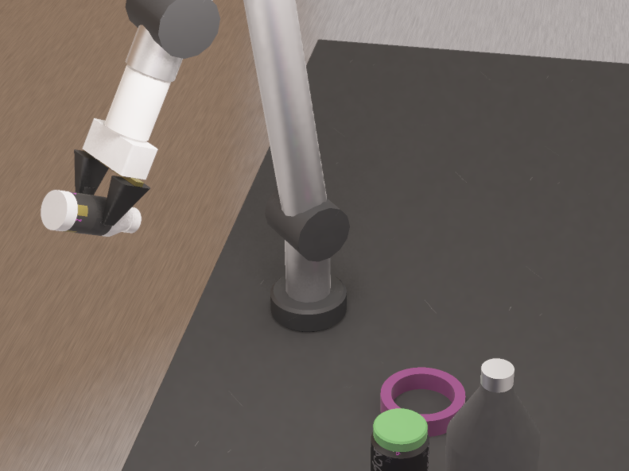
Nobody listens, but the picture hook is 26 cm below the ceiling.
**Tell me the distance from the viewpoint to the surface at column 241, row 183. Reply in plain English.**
Its depth is about 348 cm.

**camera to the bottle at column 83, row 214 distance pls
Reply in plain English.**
Close to 169 cm.

